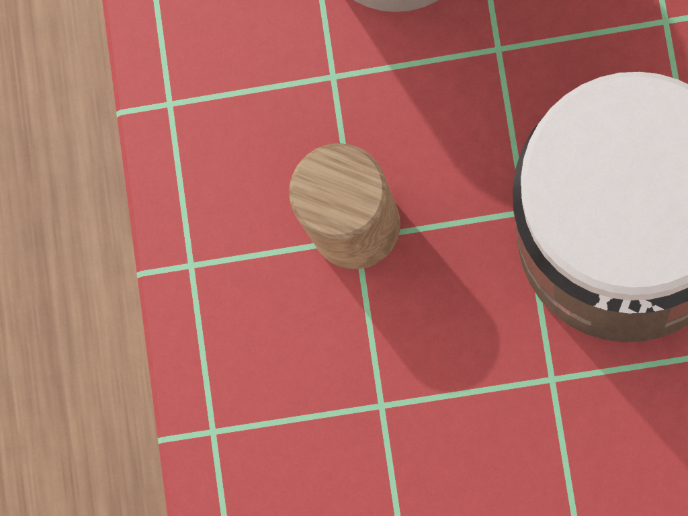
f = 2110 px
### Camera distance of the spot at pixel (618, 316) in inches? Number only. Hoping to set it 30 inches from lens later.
26

